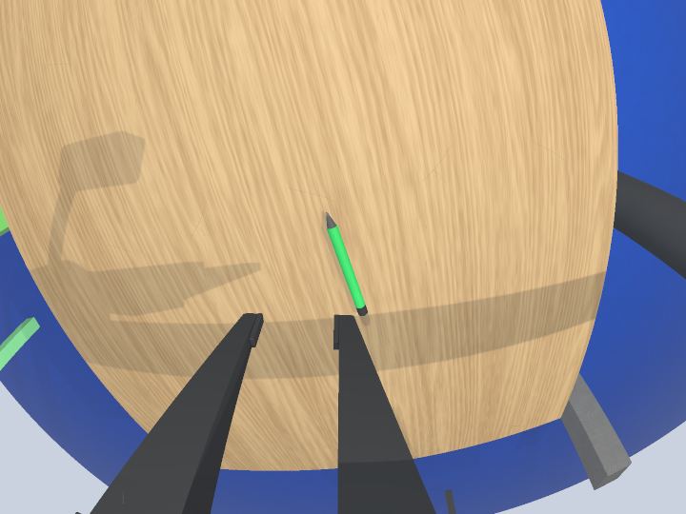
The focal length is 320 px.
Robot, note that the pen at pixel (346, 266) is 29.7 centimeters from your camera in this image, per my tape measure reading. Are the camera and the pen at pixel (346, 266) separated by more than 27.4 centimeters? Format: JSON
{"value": true}

